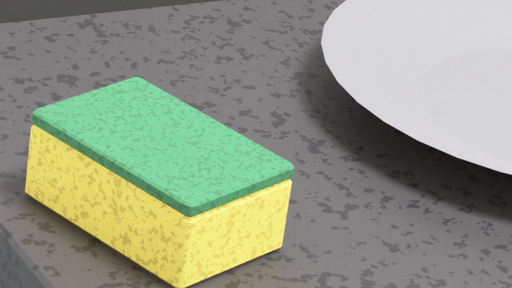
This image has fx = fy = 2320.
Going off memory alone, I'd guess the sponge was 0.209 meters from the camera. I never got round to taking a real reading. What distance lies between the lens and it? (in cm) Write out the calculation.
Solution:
Physical span ~ 11.2 cm
Edges: (32, 112), (275, 249)
Span in the image = sqrt((275 - 32)**2 + (249 - 112)**2) = 279 px
Distance = focal length * physical span / span in the image = 2320 * 11.2 / 279 = 93.1 cm
